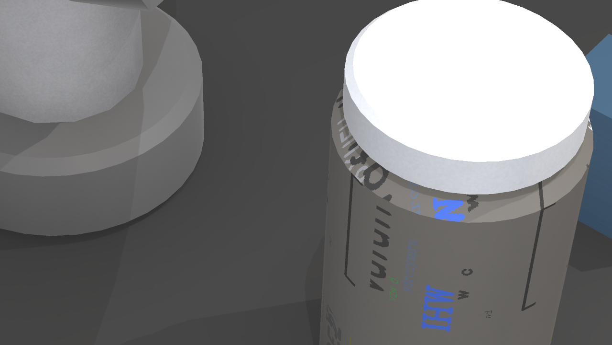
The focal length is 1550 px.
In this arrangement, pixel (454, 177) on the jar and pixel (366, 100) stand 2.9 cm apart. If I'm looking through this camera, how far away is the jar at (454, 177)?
37.4 cm
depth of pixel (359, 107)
38.2 cm
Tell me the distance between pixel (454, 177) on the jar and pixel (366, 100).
2.9 cm
